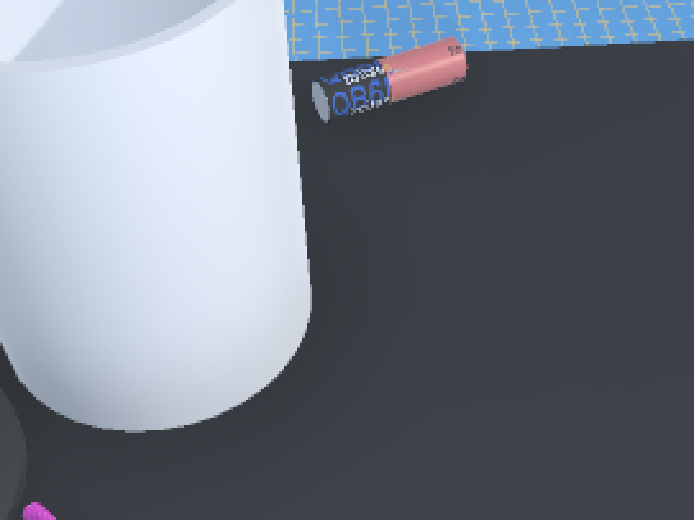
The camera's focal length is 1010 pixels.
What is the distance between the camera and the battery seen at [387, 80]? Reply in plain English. The battery seen at [387, 80] is at a depth of 33.1 cm.
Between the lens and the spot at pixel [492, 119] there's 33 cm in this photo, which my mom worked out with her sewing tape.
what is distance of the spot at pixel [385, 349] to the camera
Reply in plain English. Along the camera's viewing axis, the spot at pixel [385, 349] is 26.6 cm out.
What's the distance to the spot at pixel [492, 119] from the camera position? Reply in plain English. Measured from the camera, the spot at pixel [492, 119] is 33 cm away.
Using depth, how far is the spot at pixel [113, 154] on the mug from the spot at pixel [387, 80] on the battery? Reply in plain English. A string stretched from the spot at pixel [113, 154] on the mug to the spot at pixel [387, 80] on the battery would measure 15.3 cm.
